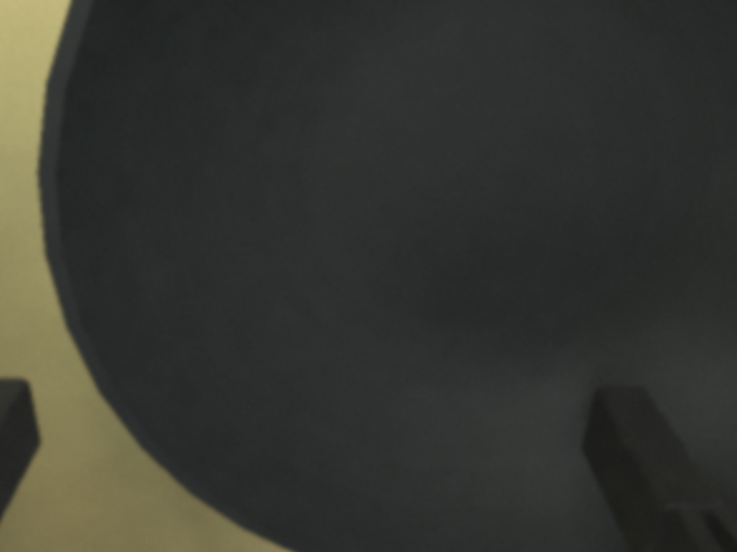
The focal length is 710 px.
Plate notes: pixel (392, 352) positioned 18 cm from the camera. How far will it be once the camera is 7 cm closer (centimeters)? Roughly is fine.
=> 11
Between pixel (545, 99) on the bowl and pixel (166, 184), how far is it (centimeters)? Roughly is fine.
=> 8
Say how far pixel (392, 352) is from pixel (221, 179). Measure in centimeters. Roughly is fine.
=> 6
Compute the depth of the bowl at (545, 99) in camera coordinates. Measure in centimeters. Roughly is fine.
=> 15
